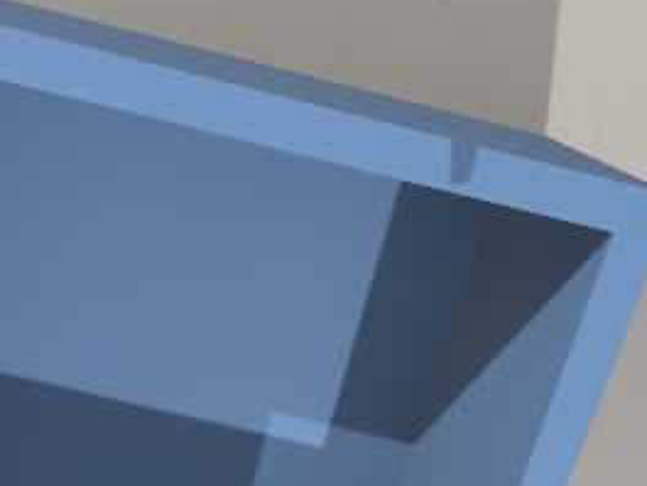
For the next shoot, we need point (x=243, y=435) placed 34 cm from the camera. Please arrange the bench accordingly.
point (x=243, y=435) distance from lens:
25.8 cm
